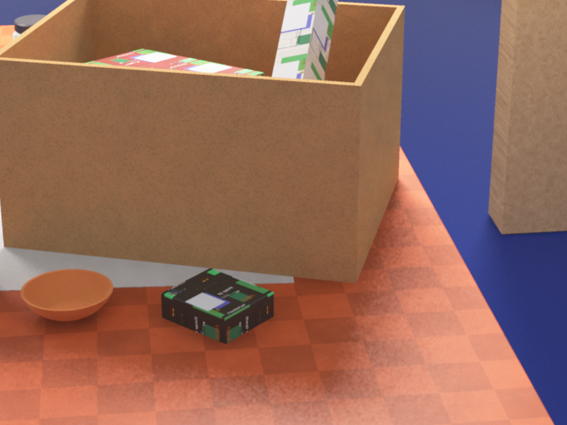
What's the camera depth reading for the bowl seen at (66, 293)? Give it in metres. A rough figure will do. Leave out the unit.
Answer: 1.5
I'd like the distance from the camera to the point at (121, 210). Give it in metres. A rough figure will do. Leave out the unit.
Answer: 1.5
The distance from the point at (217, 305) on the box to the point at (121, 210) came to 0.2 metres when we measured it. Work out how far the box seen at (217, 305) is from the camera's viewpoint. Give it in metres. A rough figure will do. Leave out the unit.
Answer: 1.4
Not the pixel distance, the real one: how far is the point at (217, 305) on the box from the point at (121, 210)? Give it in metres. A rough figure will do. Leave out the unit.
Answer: 0.2
